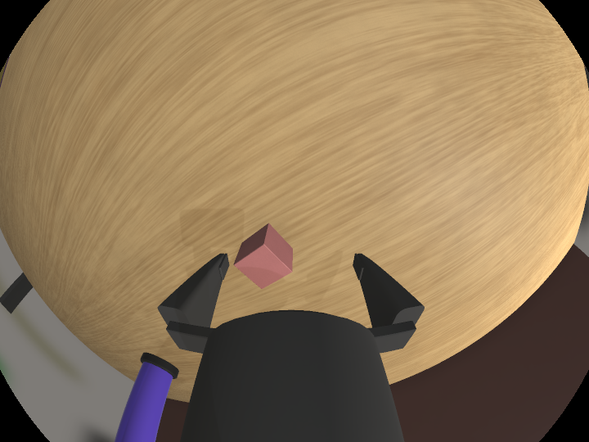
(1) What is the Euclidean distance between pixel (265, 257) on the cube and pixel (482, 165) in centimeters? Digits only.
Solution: 19.7
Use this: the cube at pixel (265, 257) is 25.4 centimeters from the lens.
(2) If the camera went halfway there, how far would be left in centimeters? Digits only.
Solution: 12.7
